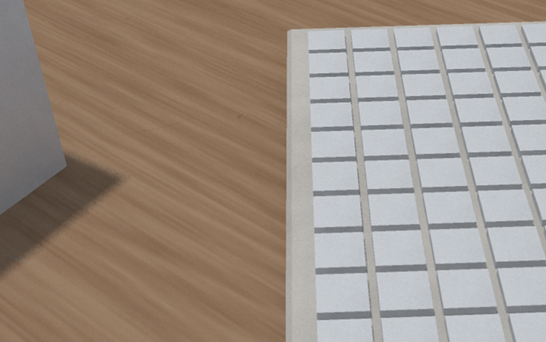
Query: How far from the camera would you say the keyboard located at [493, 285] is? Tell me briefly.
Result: 269 millimeters or so.
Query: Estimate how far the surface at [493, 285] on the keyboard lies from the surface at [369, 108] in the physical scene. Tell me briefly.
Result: I get 100 millimeters.
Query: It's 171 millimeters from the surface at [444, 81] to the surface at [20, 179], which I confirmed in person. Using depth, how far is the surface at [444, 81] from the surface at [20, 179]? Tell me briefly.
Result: From what you told me, 171 millimeters.
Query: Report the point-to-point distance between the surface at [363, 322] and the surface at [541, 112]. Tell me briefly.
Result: Straight line: 129 millimeters.
